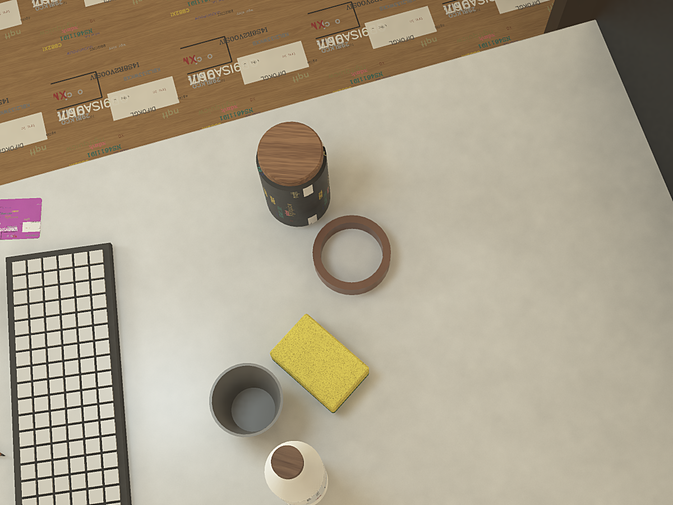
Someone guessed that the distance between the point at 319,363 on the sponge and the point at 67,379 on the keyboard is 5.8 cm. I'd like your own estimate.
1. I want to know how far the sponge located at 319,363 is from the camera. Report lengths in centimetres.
115.3 cm
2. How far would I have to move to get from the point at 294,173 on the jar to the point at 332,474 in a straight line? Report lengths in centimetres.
34.9 cm
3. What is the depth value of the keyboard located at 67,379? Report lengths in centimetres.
117.2 cm
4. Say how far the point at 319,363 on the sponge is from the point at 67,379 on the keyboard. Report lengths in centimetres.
30 cm
